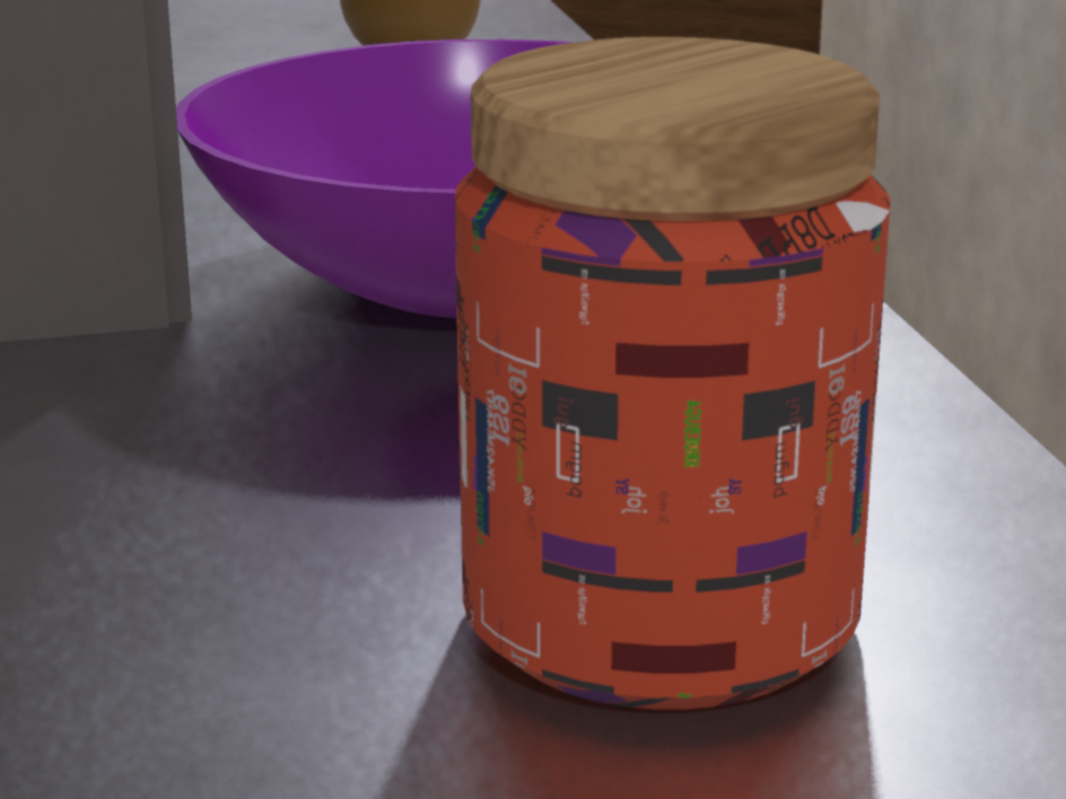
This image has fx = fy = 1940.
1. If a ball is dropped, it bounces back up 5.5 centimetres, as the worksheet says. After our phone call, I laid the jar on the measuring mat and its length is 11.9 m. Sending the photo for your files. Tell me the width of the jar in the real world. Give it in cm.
Roughly 7.1 centimetres
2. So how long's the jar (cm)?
That 11.9 m doesn't fit this picture. I'd estimate 11.9 centimetres.
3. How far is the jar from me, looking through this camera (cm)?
Roughly 30.6 centimetres
